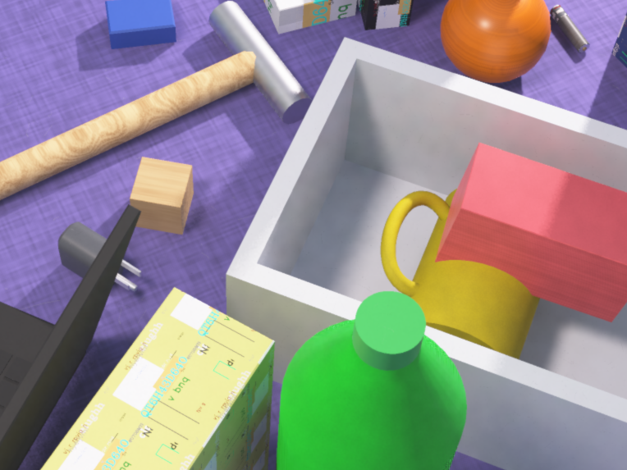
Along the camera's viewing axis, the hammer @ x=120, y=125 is 0.956 m out.
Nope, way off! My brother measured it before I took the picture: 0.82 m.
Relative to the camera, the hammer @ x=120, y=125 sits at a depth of 0.82 m.
